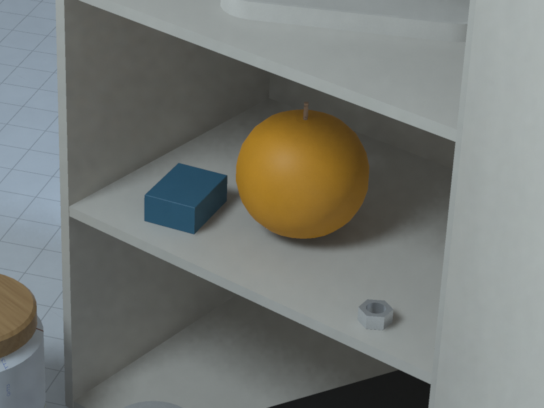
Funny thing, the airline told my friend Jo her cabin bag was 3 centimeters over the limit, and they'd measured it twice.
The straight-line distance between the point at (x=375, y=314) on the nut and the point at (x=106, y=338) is 24 centimeters.
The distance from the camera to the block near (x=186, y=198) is 102 centimeters.
